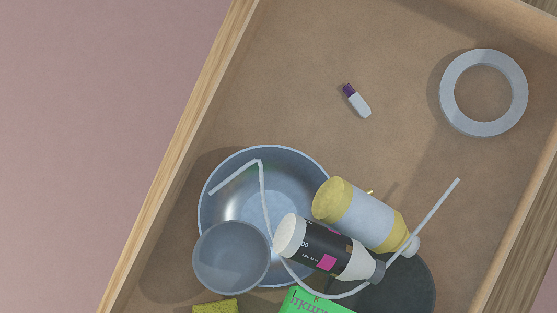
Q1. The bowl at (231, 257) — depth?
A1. Roughly 3.17m

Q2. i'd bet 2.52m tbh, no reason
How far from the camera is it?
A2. Roughly 3.17m

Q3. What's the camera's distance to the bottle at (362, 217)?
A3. Roughly 3.1m

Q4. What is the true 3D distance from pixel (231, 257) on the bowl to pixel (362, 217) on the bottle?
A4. Roughly 0.18m

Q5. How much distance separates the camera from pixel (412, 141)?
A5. Roughly 3.24m

